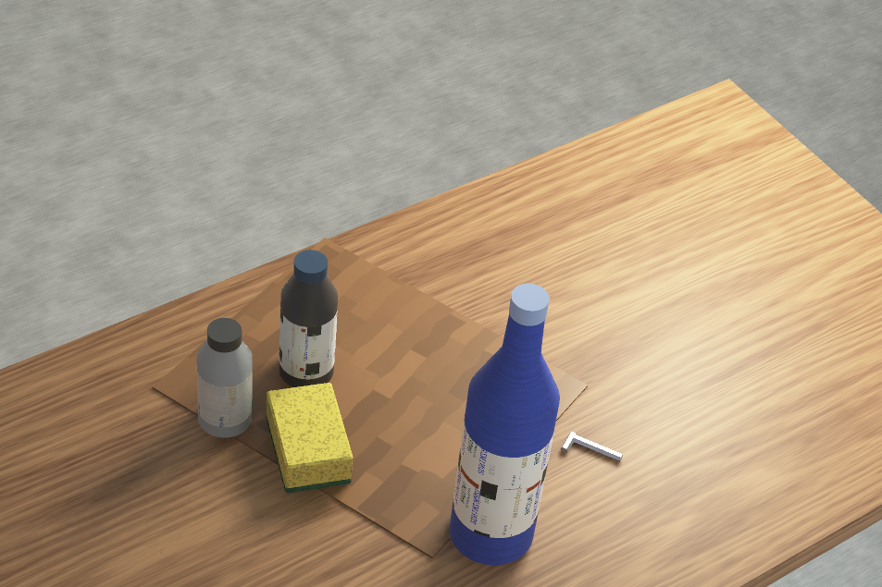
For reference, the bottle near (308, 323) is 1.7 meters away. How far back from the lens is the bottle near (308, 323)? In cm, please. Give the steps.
Distance from the camera = 170.0 cm (from the question)
There's nothing to calculate: the depth is 170.0 cm.
